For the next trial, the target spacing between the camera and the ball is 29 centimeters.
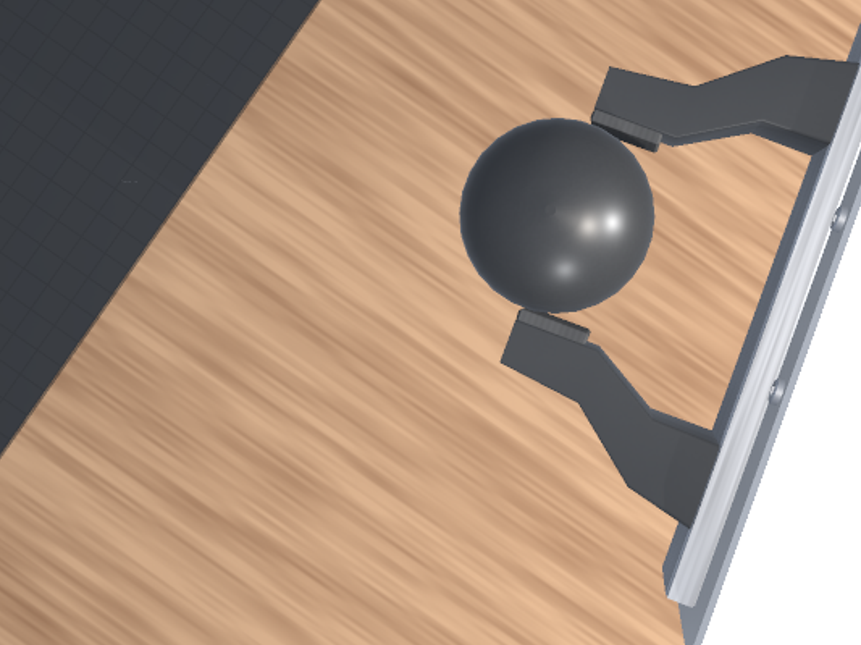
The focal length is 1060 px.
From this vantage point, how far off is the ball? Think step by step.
Real span ≈ 3.8 cm
Opposite edges: (459, 215), (653, 215)
Apparent span = 653 - 459 = 194 px
Distance = focal length × real span / apparent span = 1060 × 3.8 / 194 = 20.8 cm
